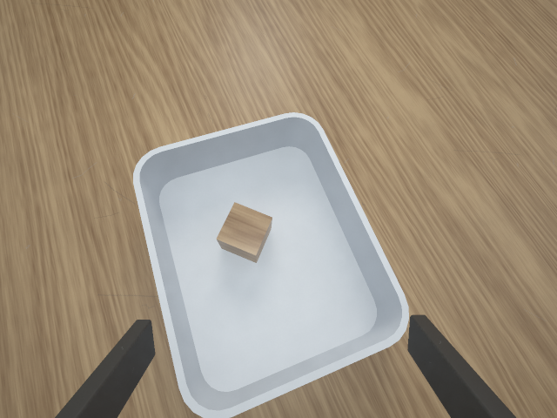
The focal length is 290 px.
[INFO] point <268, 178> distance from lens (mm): 251
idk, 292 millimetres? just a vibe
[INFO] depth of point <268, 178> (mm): 251
